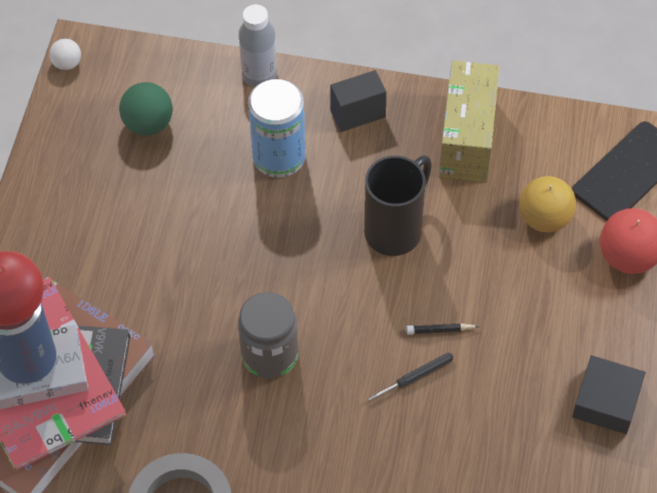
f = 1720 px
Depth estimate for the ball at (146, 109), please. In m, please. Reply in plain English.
The distance from the camera to the ball at (146, 109) is 2.12 m.
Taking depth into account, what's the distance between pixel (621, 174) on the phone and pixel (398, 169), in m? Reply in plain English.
Between pixel (621, 174) on the phone and pixel (398, 169), the distance is 0.29 m.
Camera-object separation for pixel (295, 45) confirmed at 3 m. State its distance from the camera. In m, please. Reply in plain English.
The depth of pixel (295, 45) is 3 m.
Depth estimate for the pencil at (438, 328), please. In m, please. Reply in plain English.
The range from the camera to the pencil at (438, 328) is 1.86 m.
